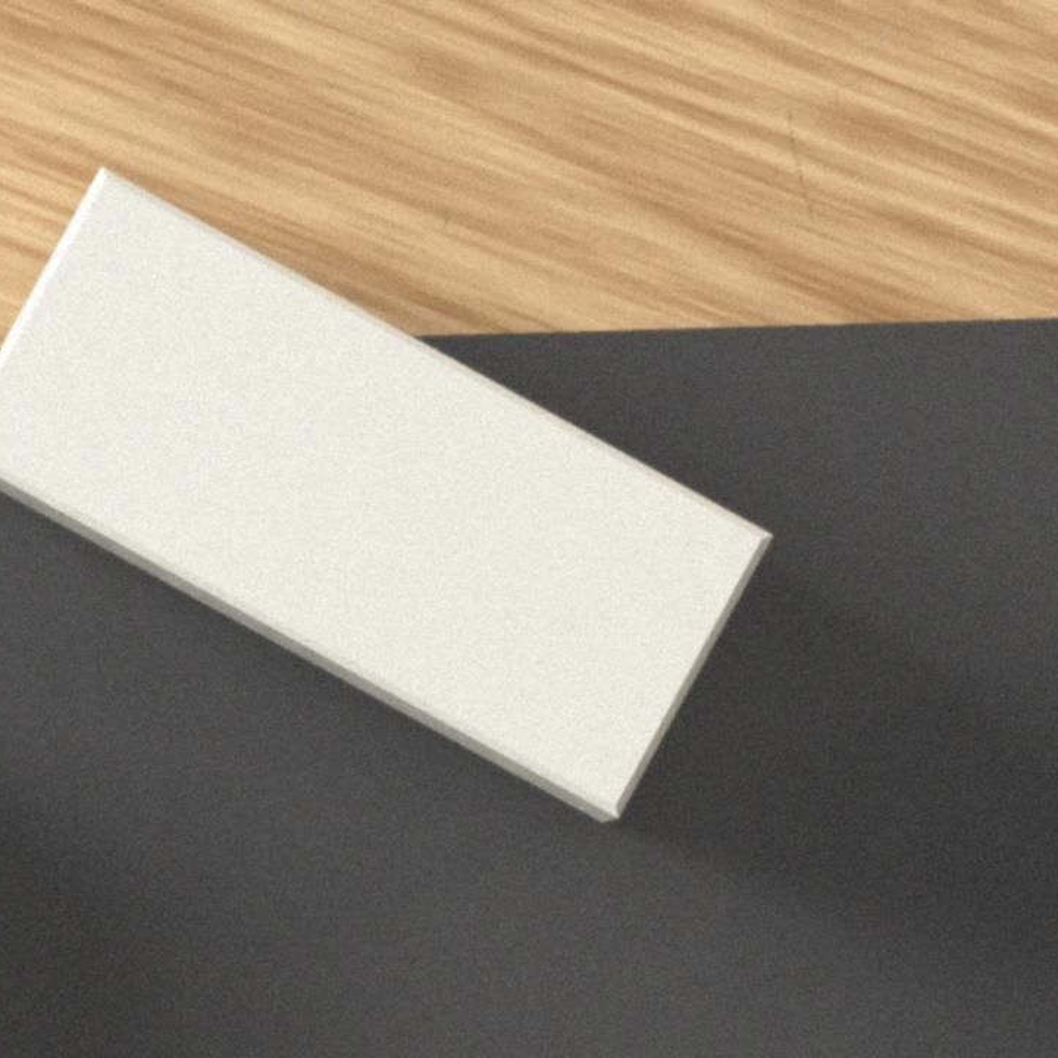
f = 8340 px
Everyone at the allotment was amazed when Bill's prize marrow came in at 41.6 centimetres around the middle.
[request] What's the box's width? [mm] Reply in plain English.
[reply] That'd be about 30 millimeters.
